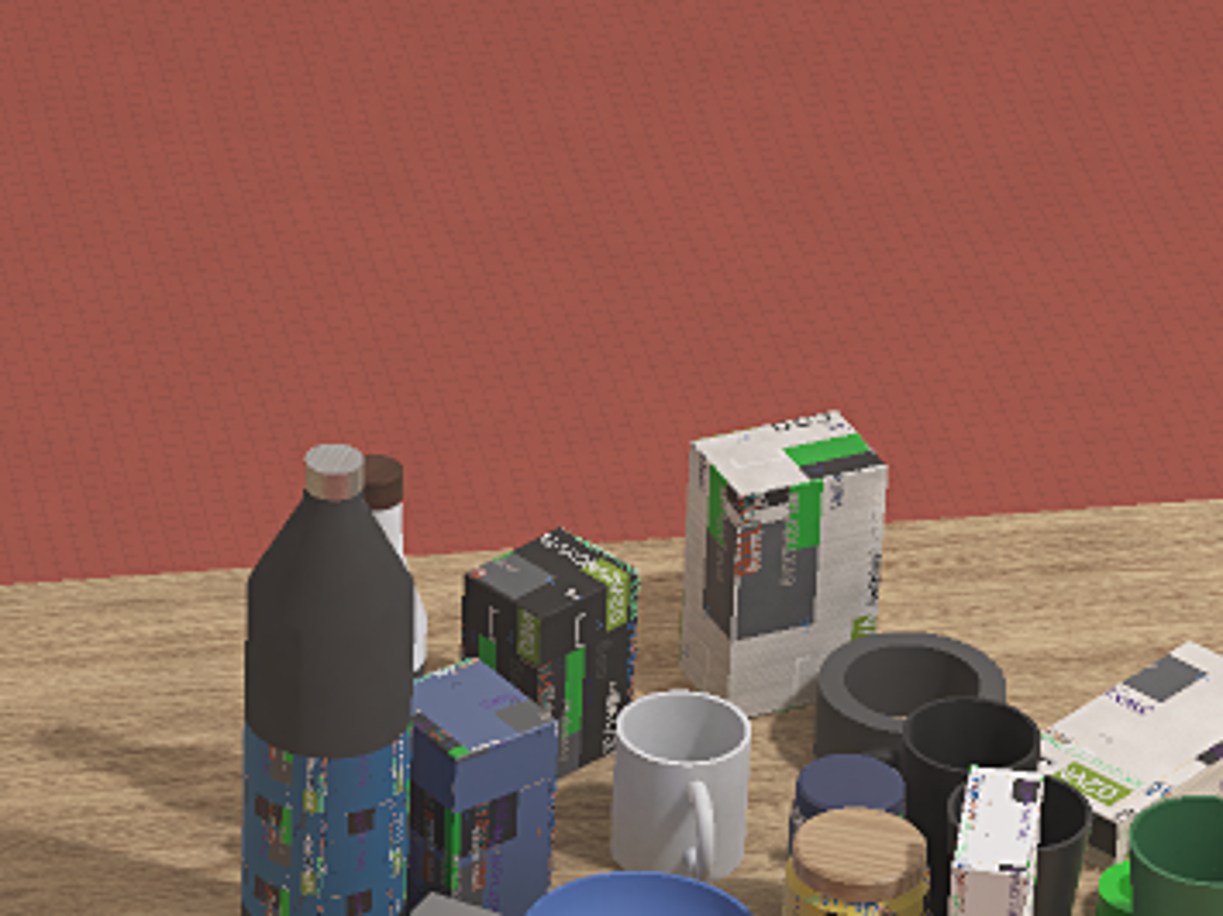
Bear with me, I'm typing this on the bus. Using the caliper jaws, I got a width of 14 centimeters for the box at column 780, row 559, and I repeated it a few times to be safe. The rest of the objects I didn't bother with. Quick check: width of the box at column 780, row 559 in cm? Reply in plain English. Based on your figure, 14 centimeters.
